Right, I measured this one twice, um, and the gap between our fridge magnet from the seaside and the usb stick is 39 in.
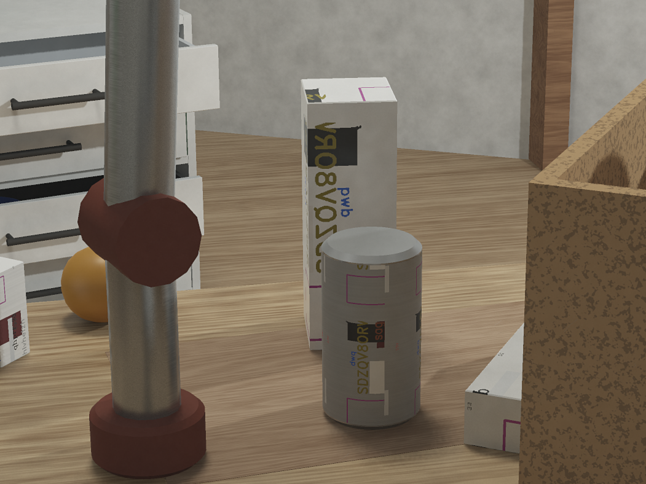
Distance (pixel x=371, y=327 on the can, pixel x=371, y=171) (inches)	6.1
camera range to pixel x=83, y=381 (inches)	47.1
